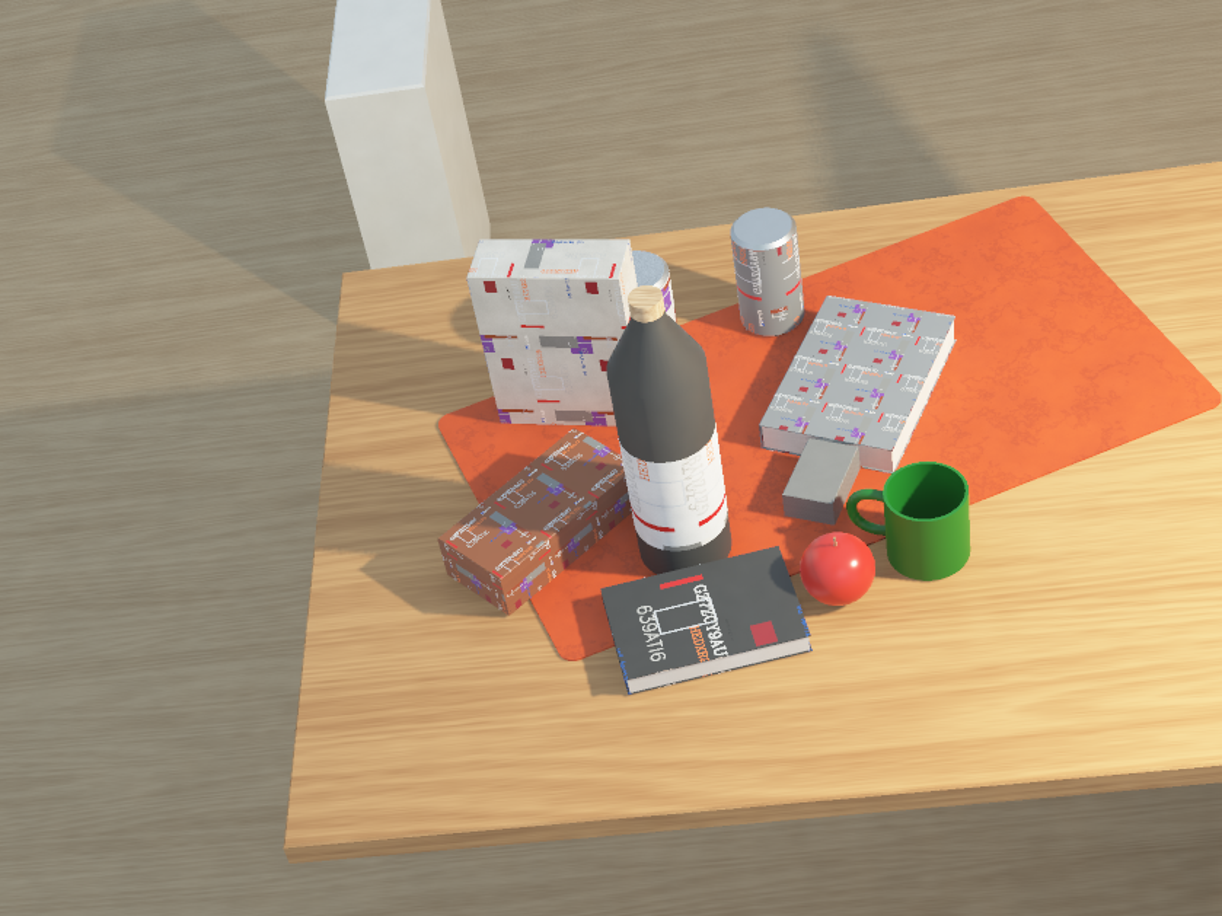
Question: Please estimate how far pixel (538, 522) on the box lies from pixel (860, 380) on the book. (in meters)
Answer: About 0.36 m

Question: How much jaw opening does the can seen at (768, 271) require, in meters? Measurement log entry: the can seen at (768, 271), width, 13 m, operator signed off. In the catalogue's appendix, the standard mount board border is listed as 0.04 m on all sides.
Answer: I think there's been a mix-up: it looks like 0.07 m, not 13 m.

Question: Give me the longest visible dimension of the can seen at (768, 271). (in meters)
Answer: About 0.13 m

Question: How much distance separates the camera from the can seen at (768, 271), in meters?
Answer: About 2.22 m

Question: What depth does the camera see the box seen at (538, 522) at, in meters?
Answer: About 2.09 m

